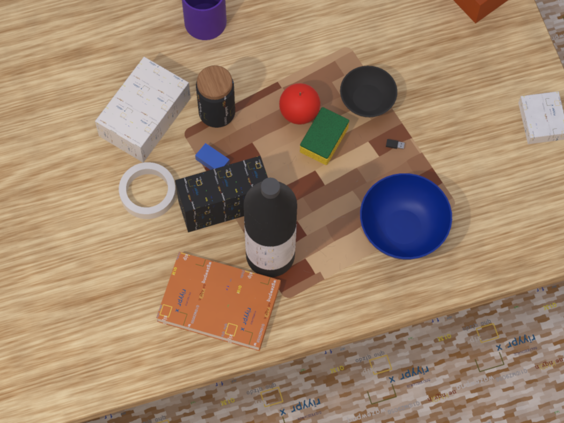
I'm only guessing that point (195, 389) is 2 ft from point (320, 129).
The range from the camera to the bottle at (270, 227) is 7 ft.
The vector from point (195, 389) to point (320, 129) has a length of 3 ft.
